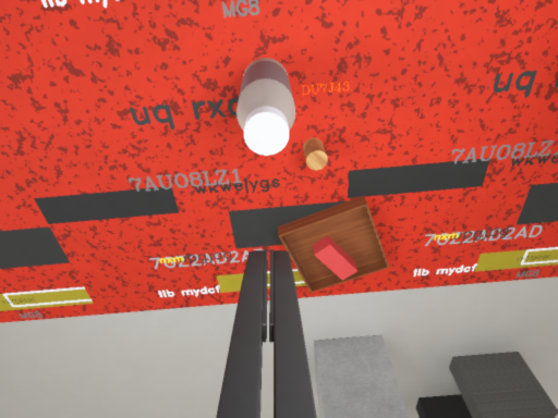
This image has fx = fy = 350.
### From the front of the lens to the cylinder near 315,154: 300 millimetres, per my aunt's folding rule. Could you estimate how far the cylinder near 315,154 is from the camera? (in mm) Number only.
300

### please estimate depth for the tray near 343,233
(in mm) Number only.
385

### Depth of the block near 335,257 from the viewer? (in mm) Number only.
382

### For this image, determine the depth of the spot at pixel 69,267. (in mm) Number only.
402

